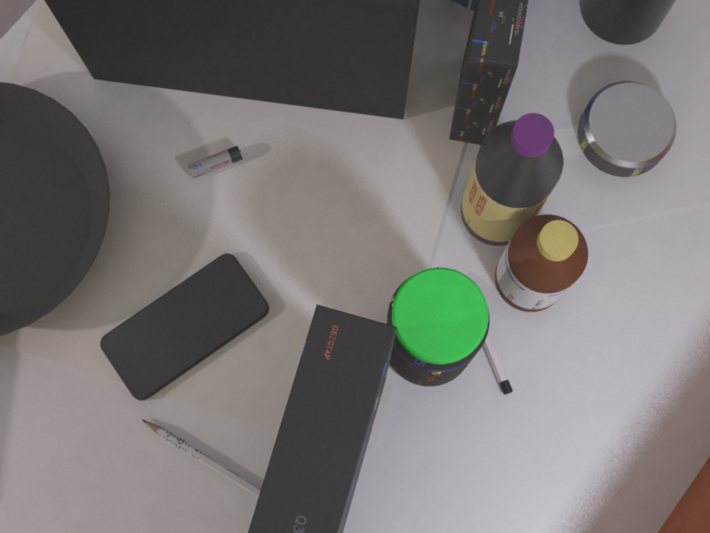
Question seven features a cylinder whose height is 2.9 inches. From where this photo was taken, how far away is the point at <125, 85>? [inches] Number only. 37.3
